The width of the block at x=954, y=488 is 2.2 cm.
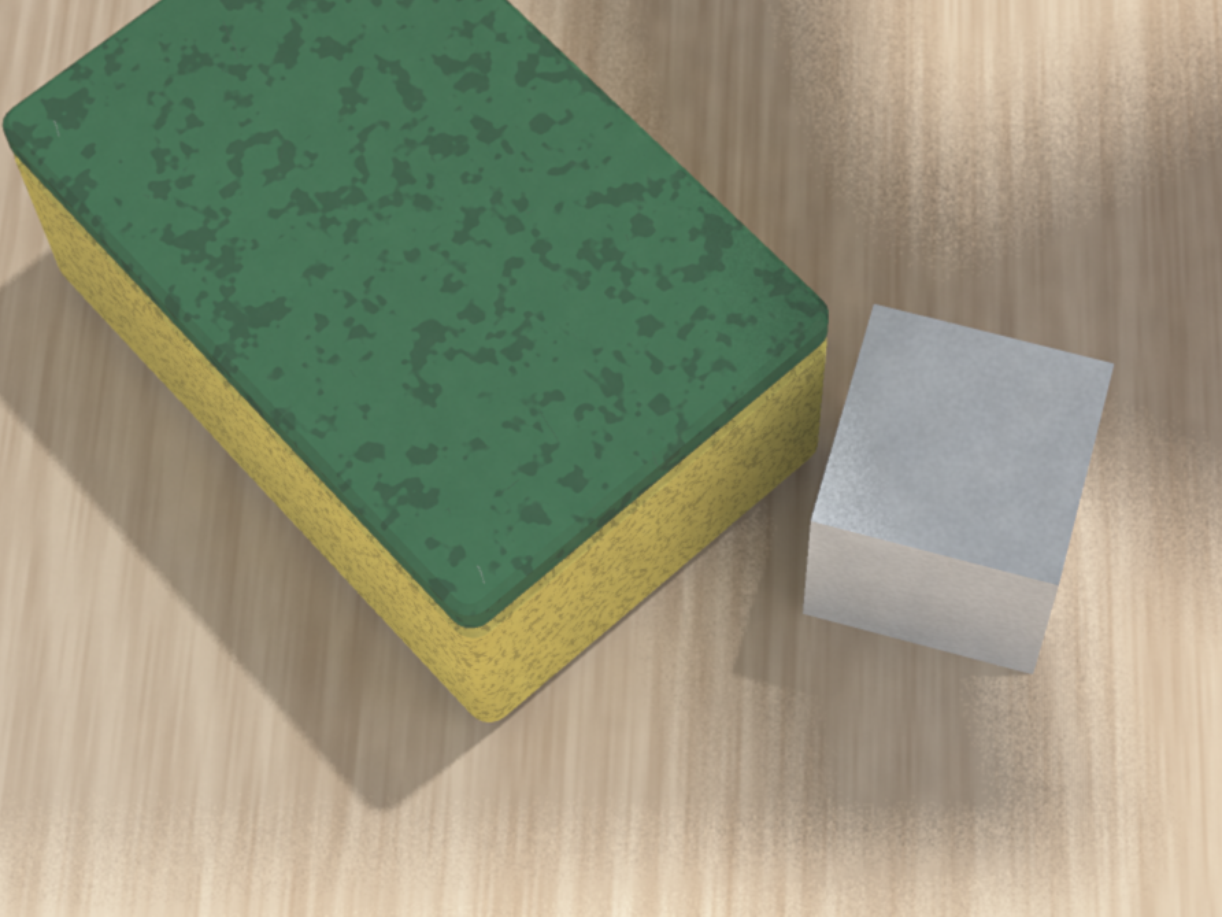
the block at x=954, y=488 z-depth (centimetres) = 26.4
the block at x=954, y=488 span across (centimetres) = 2.2
